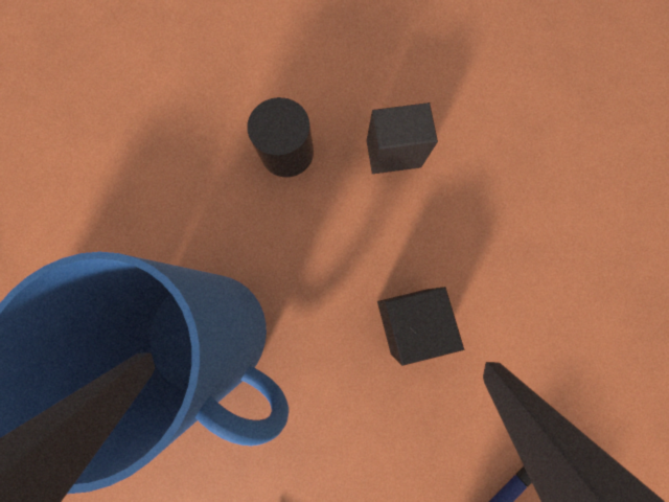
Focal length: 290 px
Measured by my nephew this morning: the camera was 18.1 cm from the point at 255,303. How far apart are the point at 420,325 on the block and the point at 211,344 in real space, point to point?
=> 10.3 cm
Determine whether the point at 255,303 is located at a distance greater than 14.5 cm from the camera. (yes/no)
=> yes
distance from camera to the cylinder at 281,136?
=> 17.6 cm
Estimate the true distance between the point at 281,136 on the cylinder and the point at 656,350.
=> 26.9 cm
